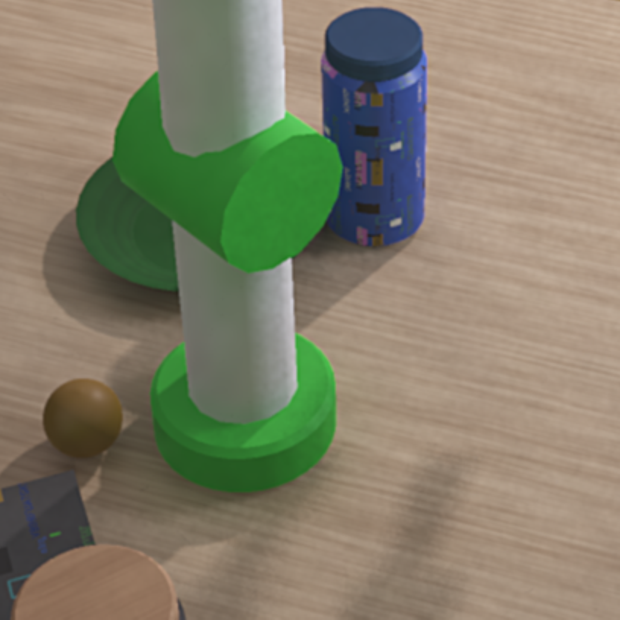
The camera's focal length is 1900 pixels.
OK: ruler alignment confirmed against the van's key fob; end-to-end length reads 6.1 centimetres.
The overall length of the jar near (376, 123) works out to 14.8 centimetres.
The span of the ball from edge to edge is 4.1 centimetres.
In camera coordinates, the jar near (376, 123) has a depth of 109.4 centimetres.
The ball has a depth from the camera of 100.2 centimetres.
